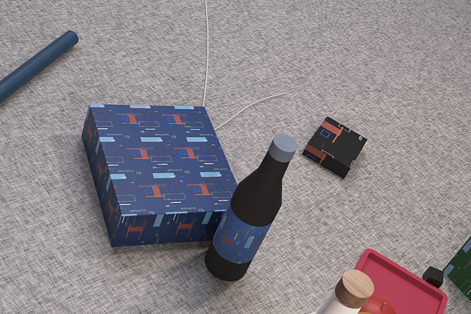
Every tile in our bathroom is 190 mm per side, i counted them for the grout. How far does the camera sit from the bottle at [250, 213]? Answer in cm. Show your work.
Physical size ~ 5.8 cm
Opposite edges: (232, 196), (274, 217)
Apparent size = sqrt((274 - 232)**2 + (217 - 196)**2) = 47 px
Focal length ~ 760 px
Distance from the camera = focal length * physical size / apparent size = 760 * 5.8 / 47 = 93.8 cm
